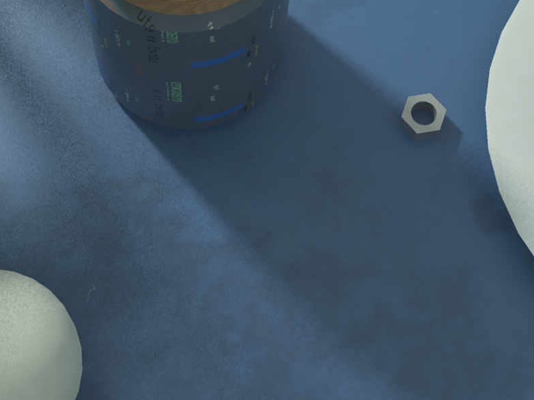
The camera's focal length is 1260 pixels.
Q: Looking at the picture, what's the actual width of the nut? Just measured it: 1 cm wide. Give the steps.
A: Actual size = 1.0 cm (as stated)
There's nothing to calculate: the width is 1.0 cm.
